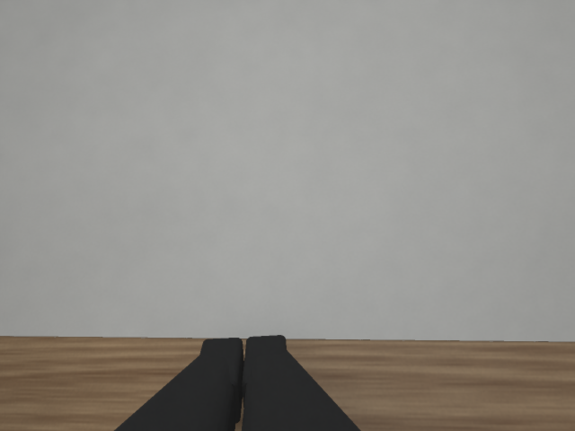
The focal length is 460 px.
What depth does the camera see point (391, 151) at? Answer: Approximately 5.9 inches
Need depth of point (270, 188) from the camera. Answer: Approximately 5.9 inches
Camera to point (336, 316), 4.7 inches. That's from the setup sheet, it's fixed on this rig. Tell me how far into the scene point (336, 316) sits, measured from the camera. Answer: 4.7 inches
